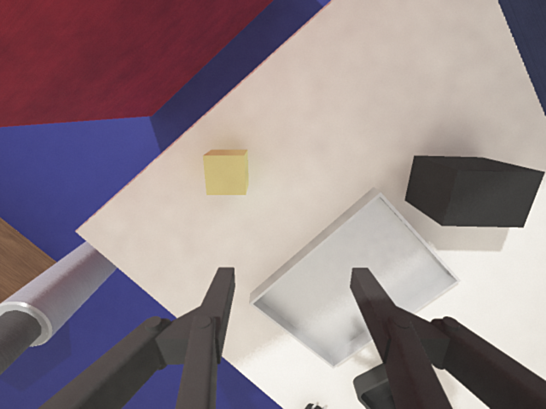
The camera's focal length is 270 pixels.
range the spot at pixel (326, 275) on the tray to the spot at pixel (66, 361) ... 61 in
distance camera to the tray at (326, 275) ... 16 in
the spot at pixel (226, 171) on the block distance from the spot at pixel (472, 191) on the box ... 10 in
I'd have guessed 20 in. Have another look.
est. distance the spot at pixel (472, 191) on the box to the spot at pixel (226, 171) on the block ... 10 in
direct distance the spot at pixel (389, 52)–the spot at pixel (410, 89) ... 2 in
